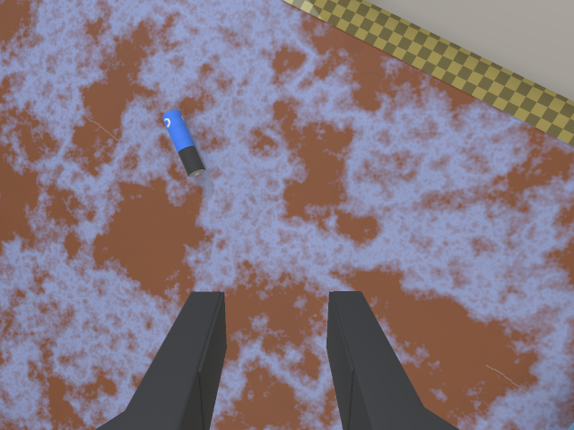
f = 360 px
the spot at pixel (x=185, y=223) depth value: 283 mm
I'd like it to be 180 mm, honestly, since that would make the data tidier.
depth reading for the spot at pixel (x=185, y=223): 283 mm
